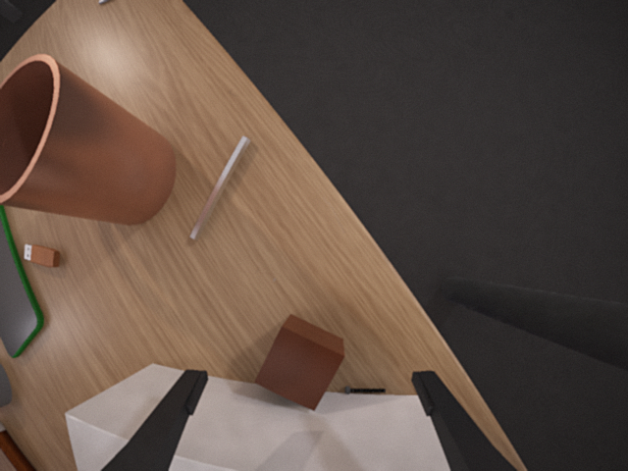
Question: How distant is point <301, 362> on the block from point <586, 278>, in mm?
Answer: 1429mm

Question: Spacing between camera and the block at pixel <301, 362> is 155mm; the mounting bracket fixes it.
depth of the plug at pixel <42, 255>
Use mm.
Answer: 197mm

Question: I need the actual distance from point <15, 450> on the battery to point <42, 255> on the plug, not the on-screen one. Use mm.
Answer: 241mm

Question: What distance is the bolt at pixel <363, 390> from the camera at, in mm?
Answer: 183mm

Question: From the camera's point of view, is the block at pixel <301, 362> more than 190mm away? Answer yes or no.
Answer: no

